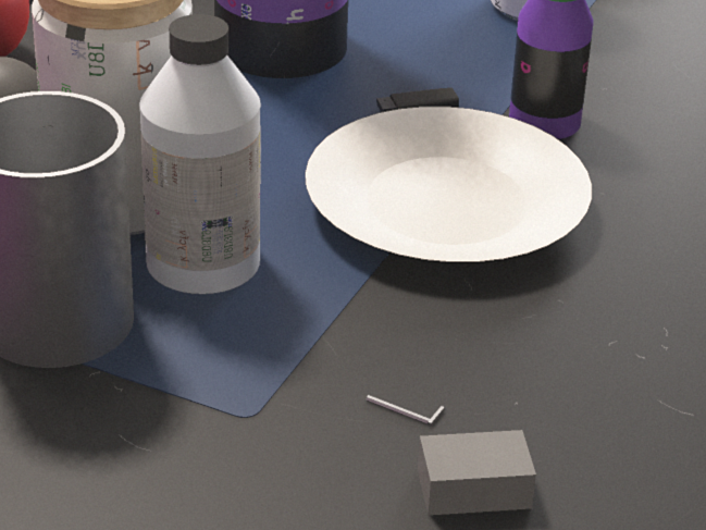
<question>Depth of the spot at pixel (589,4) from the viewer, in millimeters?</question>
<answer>1248</answer>
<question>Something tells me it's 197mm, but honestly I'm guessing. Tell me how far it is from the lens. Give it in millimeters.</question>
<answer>1248</answer>
